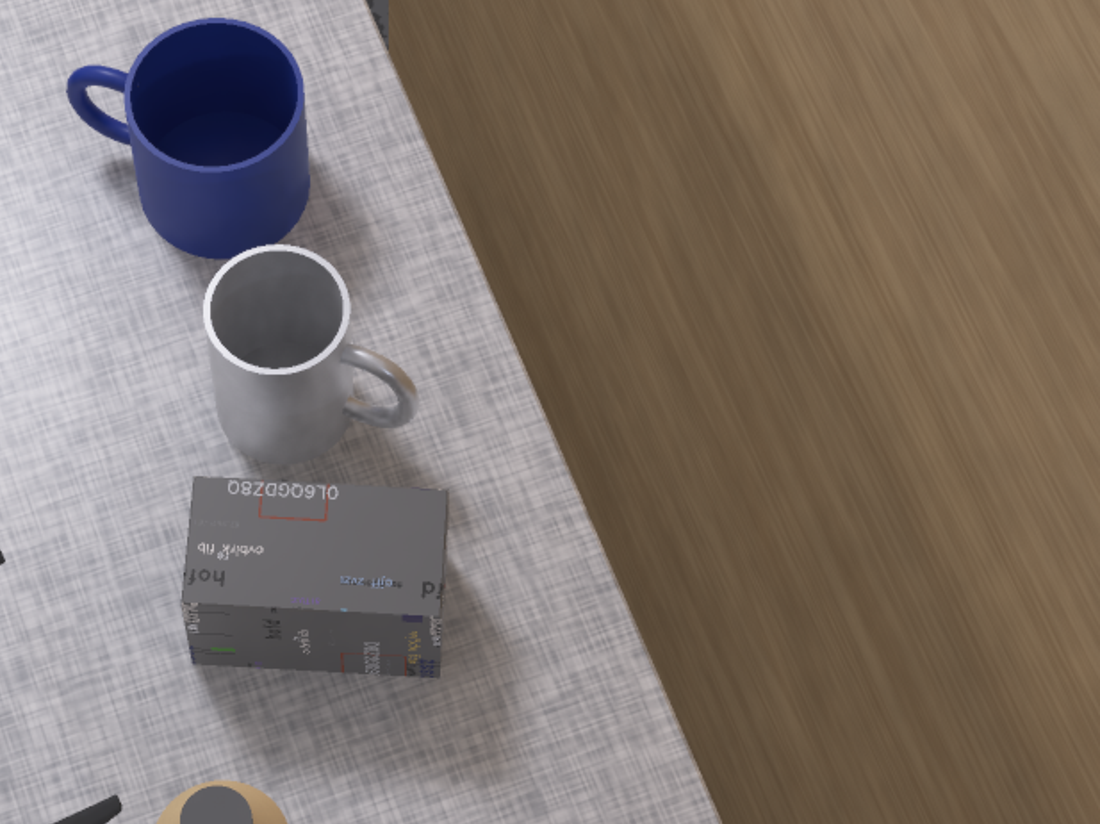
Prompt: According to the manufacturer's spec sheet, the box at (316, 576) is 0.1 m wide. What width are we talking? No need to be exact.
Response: 0.1 m

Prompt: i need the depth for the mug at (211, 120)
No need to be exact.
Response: 1.3 m

